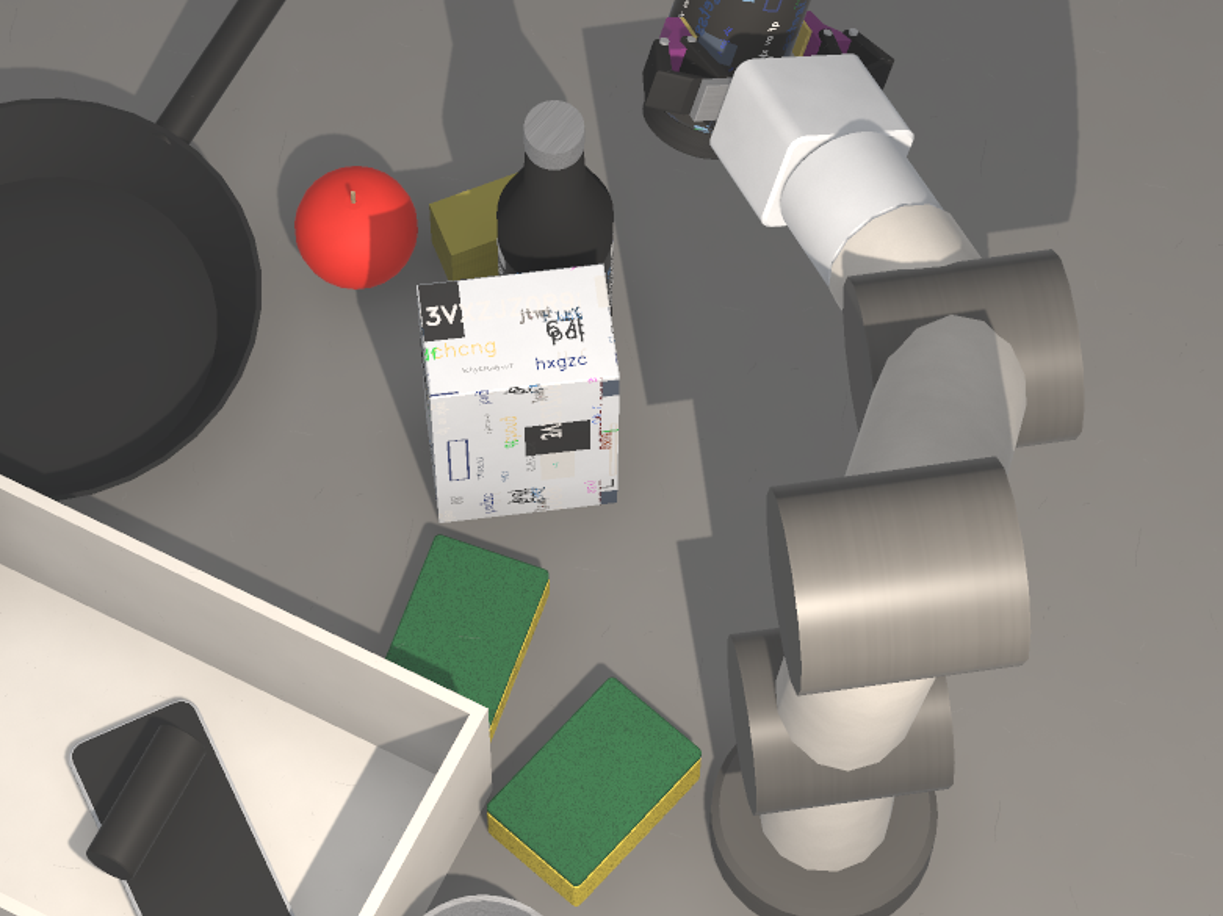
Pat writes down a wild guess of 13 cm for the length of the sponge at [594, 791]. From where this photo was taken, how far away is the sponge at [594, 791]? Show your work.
Real span: about 10.4 cm
Edges: (524, 864), (663, 717)
Span in pixels = sqrt((663 - 524)^2 + (864 - 717)^2) = 202 px
Focal length: about 4530 px
Distance from the camera = focal length * real span / span in pixels = 4530 * 10.4 / 202 = 233.2 cm
